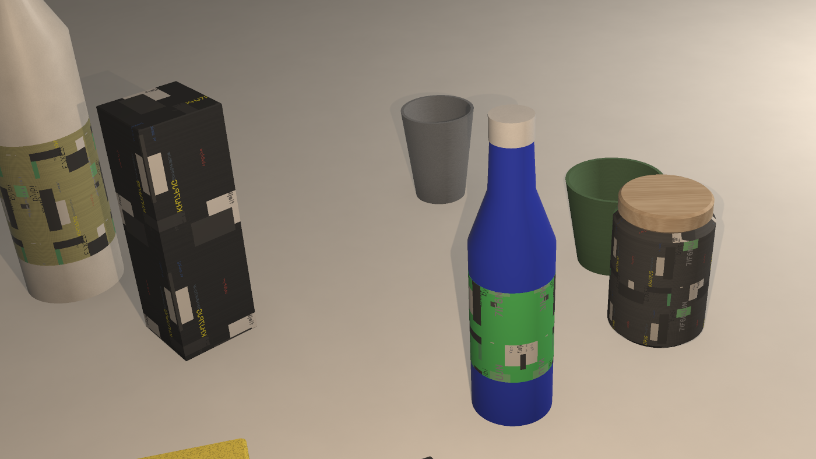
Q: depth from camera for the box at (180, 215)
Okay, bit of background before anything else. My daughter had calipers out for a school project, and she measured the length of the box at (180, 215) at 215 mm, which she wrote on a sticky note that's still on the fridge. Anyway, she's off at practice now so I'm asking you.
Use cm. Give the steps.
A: Real size ≈ 21.5 cm (given)
Opposite edges: (155, 88), (214, 347)
Size in pixels = √((214 - 155)² + (347 - 88)²) = 266 px
Focal length ≈ 980 px
Distance from the camera = focal length × real size / size in pixels = 980 × 21.5 / 266 = 79.2 cm
